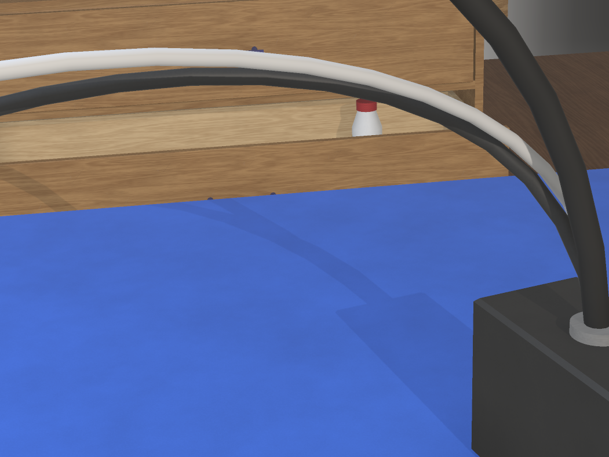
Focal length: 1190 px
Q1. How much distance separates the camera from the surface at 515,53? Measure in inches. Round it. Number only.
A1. 17

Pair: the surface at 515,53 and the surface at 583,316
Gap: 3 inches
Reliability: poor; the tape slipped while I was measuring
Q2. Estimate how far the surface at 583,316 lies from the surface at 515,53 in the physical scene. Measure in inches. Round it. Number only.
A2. 5

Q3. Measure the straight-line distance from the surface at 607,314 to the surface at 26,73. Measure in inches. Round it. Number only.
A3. 10

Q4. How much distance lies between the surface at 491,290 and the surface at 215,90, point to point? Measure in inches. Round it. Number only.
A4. 39

